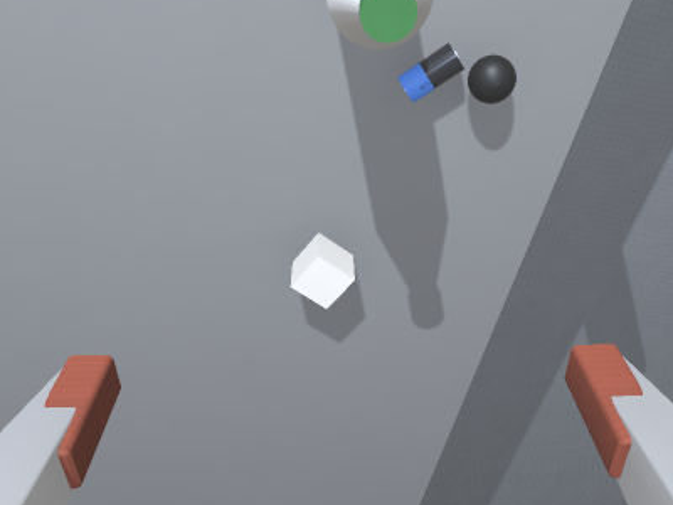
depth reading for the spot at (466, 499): 210.2 centimetres
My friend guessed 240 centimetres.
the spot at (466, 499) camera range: 210.2 centimetres
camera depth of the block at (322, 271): 57.8 centimetres
